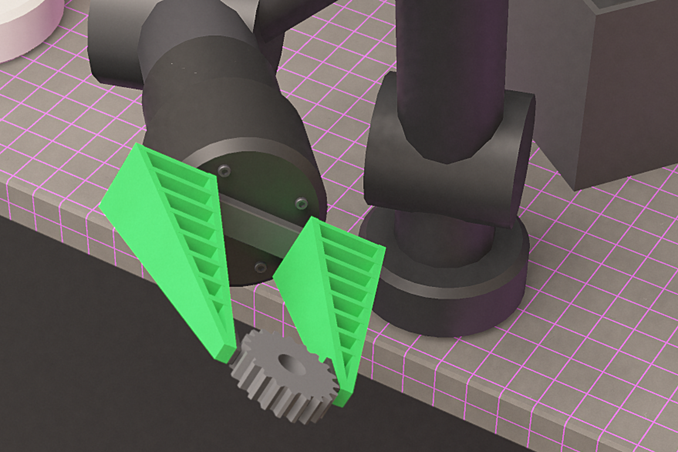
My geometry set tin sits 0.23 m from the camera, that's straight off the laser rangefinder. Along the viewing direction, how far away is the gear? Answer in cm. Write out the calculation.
Actual size ≈ 3.6 cm
Endpoints: (241, 348), (329, 407)
Size in pixels = √((329 - 241)² + (407 - 348)²) = 106 px
Focal length ≈ 2110 px
Distance = focal length · actual size / size in pixels = 2110 · 3.6 / 106 = 71.7 cm
